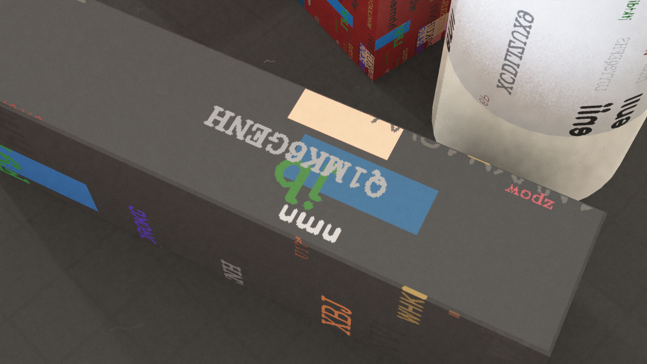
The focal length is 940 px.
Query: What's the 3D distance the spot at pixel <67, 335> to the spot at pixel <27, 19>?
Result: 86 mm
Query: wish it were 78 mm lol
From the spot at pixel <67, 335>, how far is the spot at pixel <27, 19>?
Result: 86 mm
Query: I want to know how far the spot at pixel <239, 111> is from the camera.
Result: 234 mm
